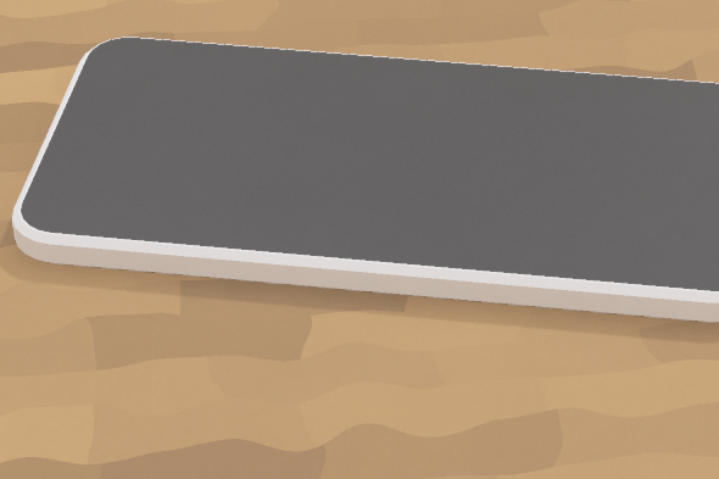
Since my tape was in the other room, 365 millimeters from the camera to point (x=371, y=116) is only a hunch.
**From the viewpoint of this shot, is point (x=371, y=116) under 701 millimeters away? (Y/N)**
Y.

